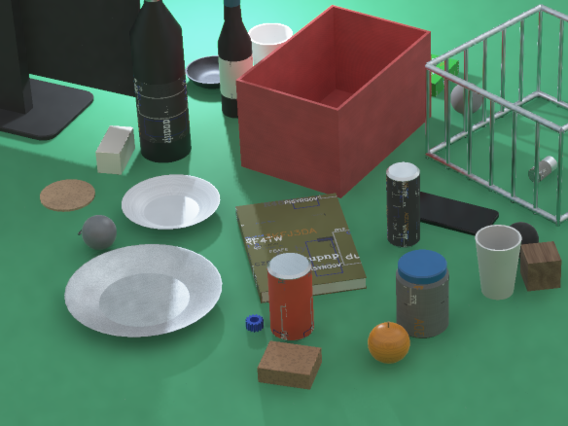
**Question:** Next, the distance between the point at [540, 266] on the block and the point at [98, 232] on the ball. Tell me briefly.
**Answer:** About 70 centimeters, straight-line.

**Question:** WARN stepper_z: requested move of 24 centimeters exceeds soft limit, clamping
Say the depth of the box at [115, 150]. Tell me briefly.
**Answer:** Around 351 centimeters.

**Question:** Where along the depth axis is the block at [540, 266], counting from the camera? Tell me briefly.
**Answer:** Its depth is about 317 centimeters.

